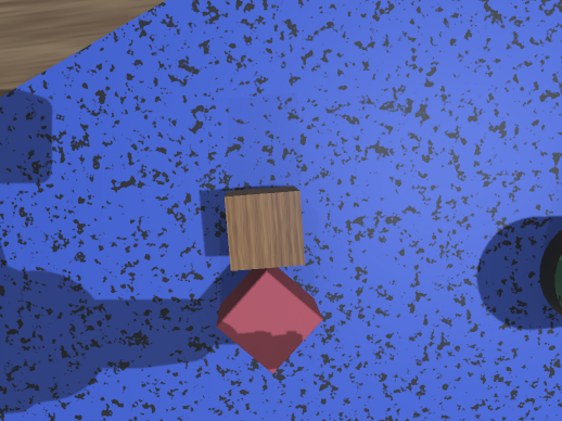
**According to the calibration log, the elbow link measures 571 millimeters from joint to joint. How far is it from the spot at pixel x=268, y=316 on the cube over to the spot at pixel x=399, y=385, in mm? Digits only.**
105

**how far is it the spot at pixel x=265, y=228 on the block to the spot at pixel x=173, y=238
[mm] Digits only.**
64

